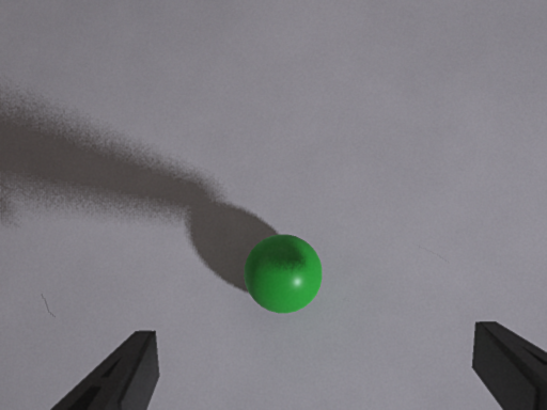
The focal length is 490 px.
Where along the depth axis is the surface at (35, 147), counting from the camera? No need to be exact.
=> 23 cm
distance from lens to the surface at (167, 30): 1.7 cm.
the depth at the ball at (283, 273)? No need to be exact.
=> 17 cm
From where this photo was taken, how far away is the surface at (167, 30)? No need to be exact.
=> 1.7 cm can't be right. It looks like about 24 cm.
